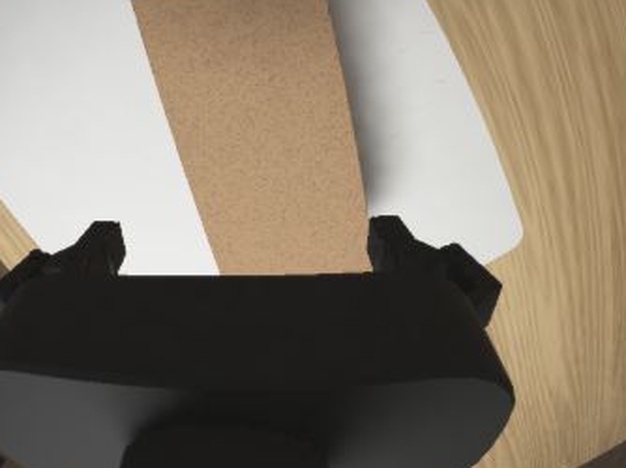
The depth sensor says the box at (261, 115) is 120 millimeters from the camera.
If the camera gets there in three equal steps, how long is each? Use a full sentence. That comes to 40 millimeters.
